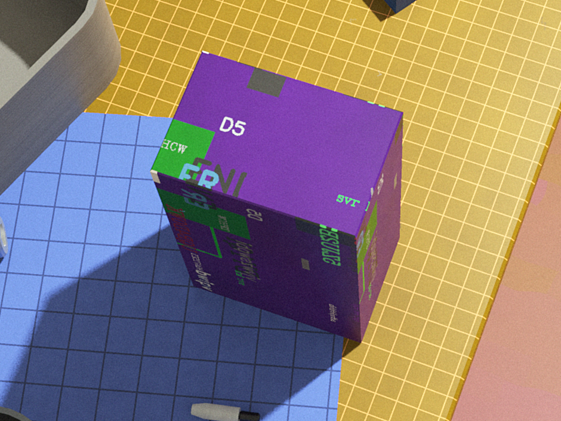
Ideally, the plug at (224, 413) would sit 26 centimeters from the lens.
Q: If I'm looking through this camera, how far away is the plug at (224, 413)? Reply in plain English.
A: It's roughly 77 centimeters from the lens.
